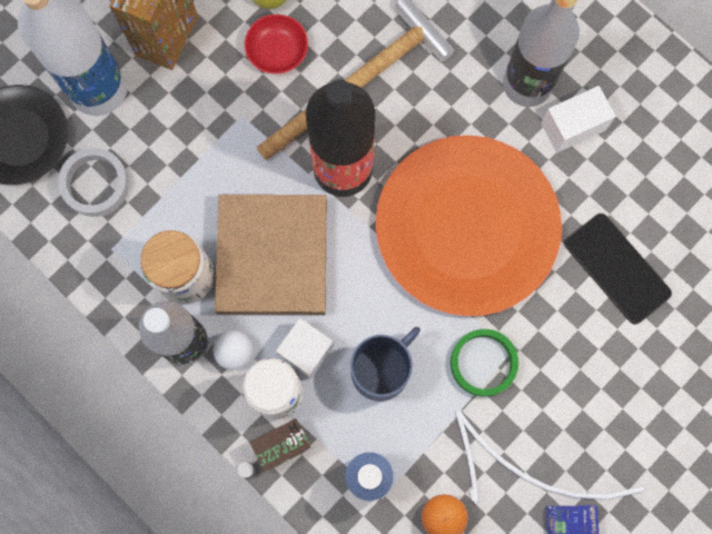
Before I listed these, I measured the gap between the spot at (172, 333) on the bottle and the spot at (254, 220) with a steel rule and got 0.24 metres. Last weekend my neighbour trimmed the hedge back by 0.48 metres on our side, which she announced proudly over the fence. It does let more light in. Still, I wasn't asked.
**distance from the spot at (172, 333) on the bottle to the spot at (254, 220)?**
0.24 metres

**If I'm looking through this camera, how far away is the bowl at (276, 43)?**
1.52 metres

